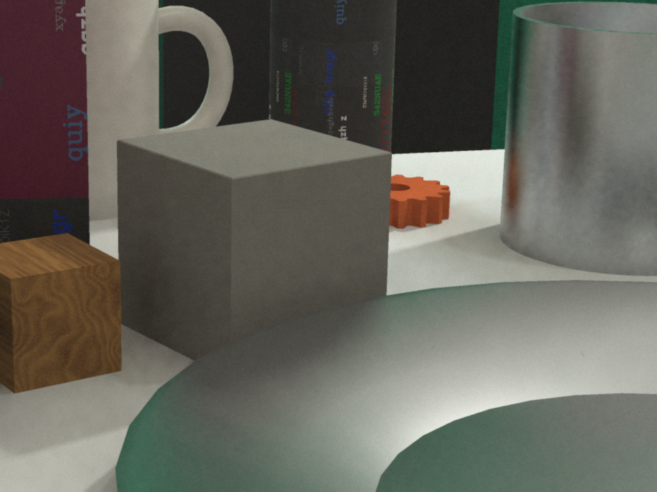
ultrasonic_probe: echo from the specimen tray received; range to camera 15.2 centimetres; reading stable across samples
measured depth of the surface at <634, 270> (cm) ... 52.6
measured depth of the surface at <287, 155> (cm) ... 43.4
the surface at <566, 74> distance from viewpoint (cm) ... 51.8
